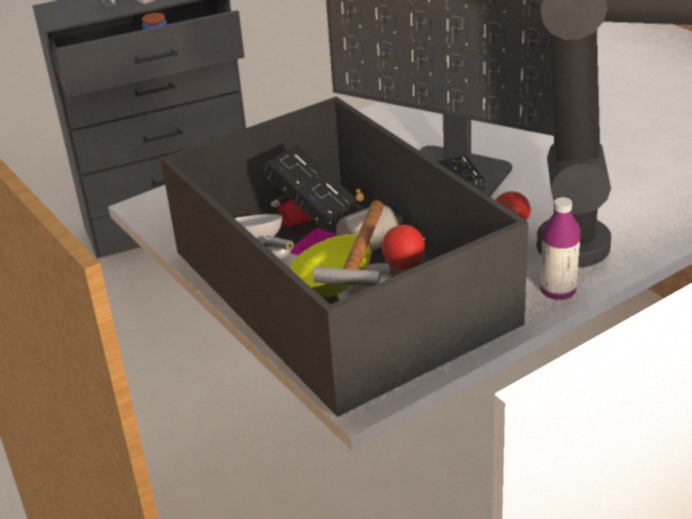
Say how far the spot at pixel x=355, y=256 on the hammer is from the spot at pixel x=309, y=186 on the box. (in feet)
Approx. 0.9 feet.
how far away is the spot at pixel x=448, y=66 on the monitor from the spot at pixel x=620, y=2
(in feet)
Approx. 1.7 feet.
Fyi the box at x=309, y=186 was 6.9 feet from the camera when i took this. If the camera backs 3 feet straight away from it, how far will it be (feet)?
9.9 feet.
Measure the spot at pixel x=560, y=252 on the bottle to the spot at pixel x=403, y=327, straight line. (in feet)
Approx. 1.1 feet.
